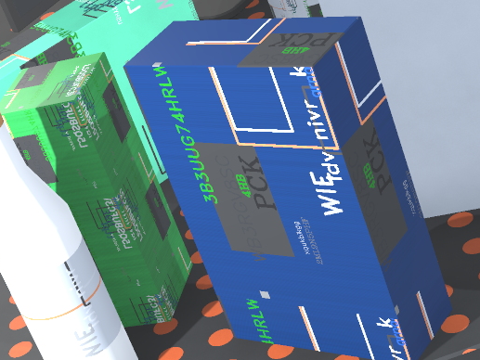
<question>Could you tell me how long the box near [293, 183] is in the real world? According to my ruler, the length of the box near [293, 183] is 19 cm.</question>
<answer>19 cm</answer>
